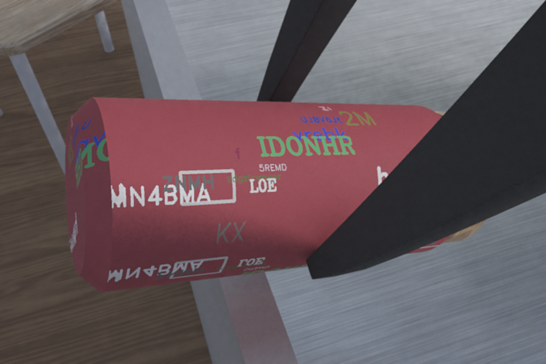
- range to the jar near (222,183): 16.1 centimetres
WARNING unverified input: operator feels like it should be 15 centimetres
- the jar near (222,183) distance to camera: 16.1 centimetres
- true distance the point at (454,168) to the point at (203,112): 8.1 centimetres
